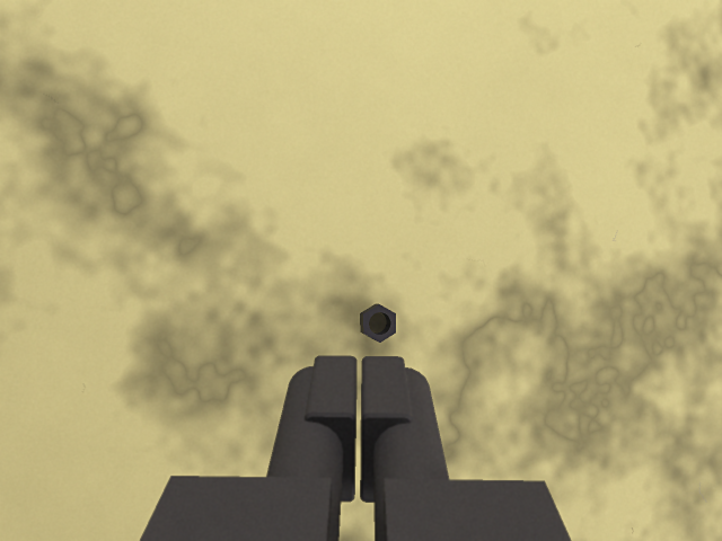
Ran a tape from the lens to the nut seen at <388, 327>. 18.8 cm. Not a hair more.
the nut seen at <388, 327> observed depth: 18.8 cm
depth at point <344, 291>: 19 cm
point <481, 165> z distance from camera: 20.1 cm
